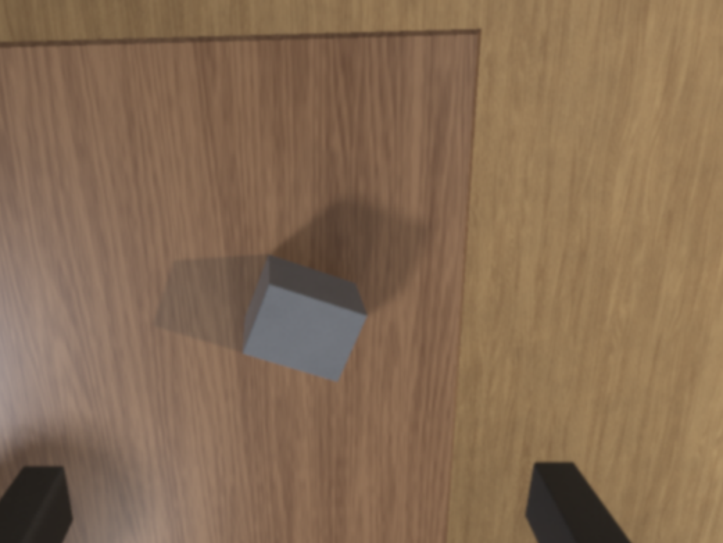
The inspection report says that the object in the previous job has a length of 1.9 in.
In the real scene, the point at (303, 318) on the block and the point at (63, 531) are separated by 4.7 in, point to point.
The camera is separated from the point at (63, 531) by 4.2 in.
